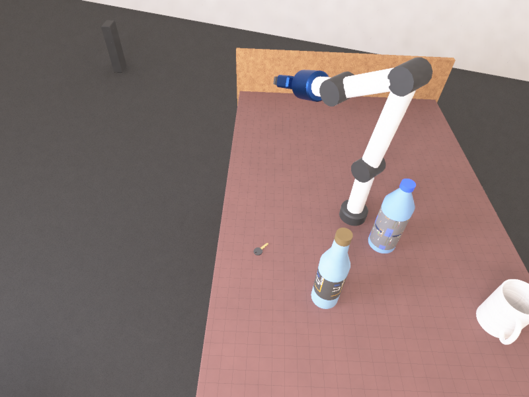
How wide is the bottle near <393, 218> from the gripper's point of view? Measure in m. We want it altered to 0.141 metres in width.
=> 0.066 metres
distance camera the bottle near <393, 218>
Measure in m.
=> 0.804 metres
